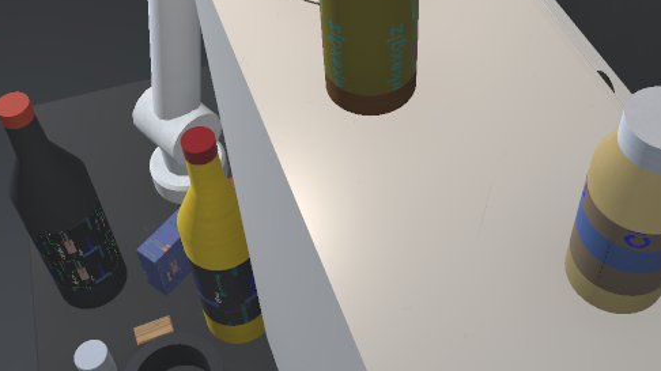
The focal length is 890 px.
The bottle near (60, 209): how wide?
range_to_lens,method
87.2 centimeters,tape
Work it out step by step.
Depth ≈ 87.2 cm (your figure)
Endpoints: (21, 216), (90, 181)
Size in the image = √((90 - 21)² + (216 - 181)²) = 77 px
Actual size = depth × size in the image / focal length = 87.2 × 77 / 890 = 7.5 cm
